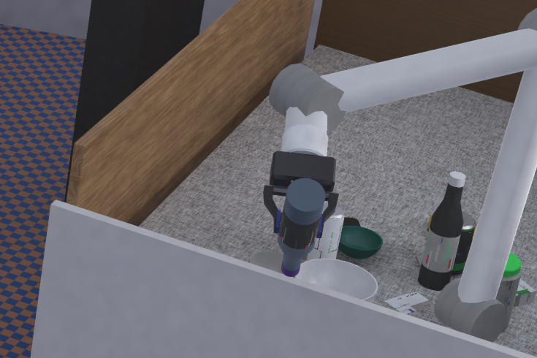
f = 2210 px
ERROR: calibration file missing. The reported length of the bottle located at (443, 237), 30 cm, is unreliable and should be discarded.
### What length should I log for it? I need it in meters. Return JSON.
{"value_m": 0.24}

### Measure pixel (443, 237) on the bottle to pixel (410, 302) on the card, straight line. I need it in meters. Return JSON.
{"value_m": 0.14}

